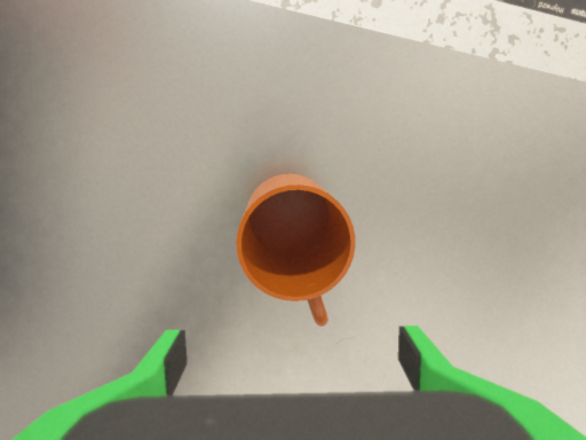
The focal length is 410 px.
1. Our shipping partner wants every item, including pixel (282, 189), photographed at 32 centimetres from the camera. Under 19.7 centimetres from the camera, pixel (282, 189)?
No
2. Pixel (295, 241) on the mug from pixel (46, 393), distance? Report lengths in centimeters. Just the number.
26
